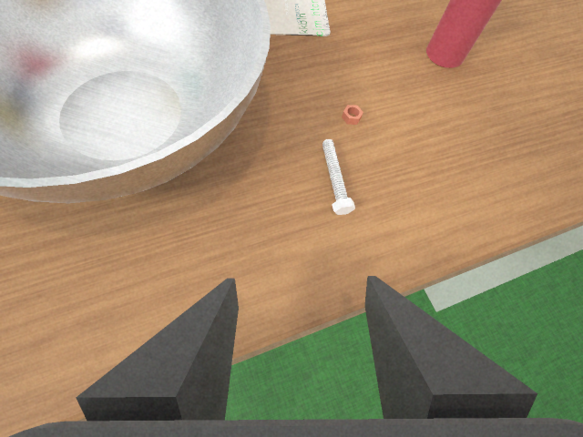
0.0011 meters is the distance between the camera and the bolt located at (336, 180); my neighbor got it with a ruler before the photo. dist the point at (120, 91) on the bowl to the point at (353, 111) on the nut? 0.13 meters.
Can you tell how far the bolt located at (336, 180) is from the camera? Roughly 0.17 meters. The 0.0011 meters figure must have the wrong number or unit.
